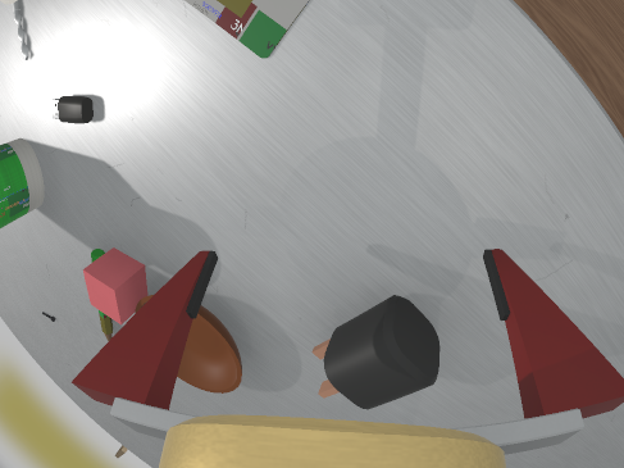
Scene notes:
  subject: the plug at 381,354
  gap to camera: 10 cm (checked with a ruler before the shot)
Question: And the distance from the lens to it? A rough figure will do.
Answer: 10 cm.

